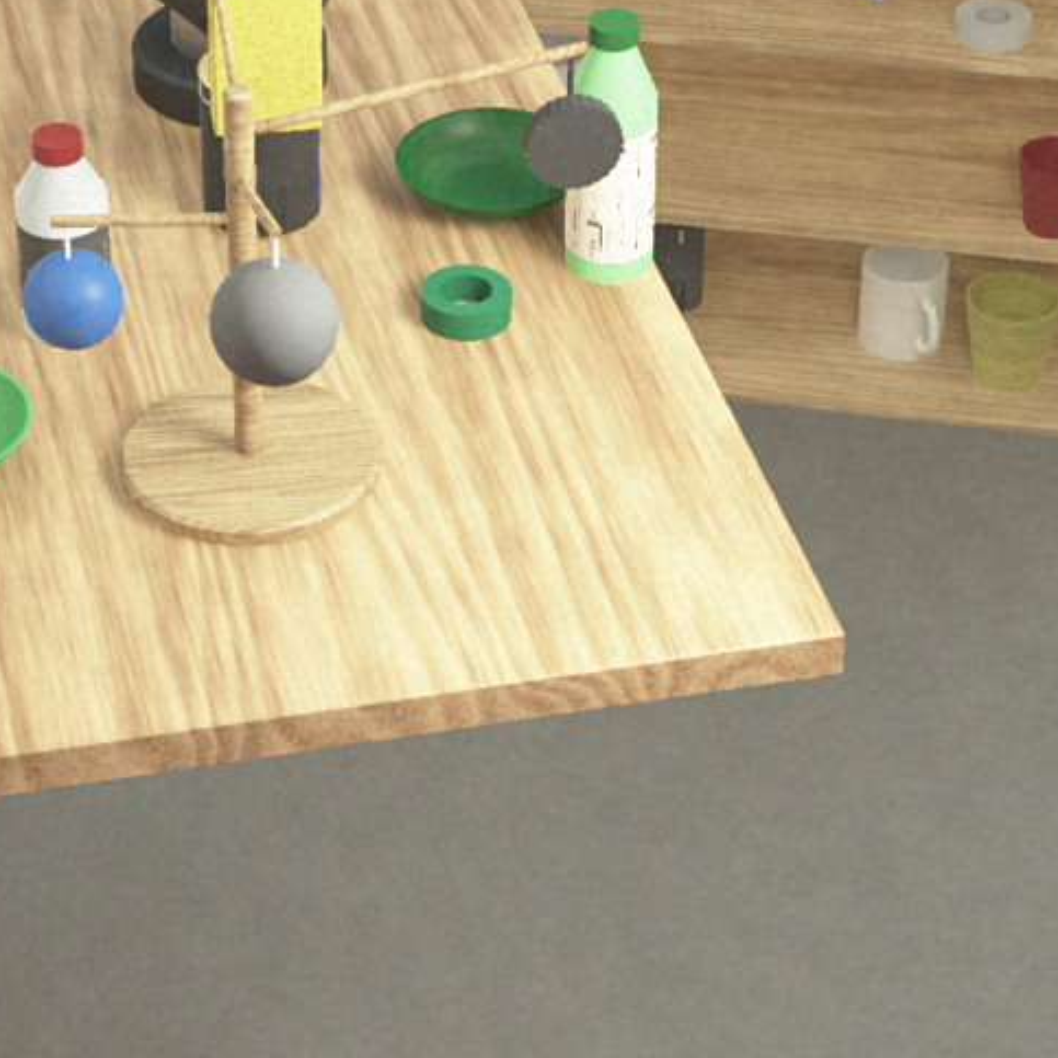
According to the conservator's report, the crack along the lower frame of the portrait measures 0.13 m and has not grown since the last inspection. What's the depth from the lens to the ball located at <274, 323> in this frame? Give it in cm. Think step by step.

True span ≈ 6.5 cm
Edge pixels: (209, 322), (338, 322)
Span in pixels = 338 - 209 = 129 px
Focal length ≈ 4020 px
Depth = focal length * true span / span in pixels = 4020 * 6.5 / 129 = 202.6 cm
